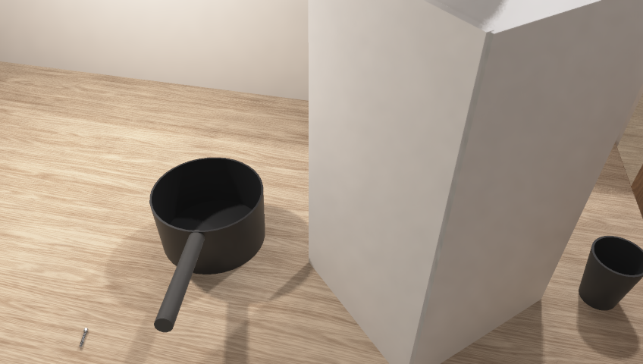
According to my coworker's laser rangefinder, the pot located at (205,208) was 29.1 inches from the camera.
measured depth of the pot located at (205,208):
29.1 inches
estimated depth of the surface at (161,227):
24.6 inches
